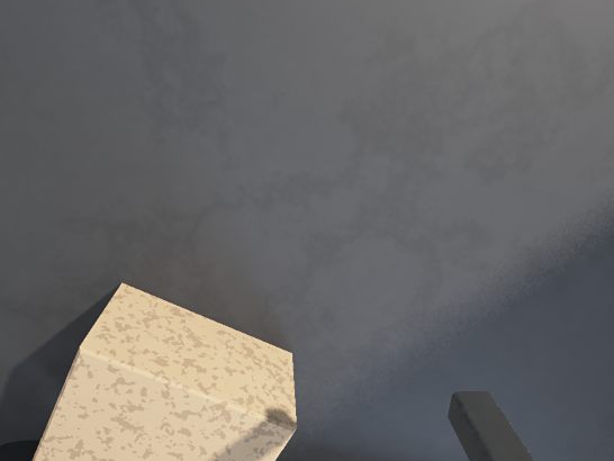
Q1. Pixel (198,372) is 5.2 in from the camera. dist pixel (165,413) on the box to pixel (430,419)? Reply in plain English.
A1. It comes to 4.4 in.

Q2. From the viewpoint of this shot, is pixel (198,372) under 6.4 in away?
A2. yes

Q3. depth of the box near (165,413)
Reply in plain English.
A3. 5 in.

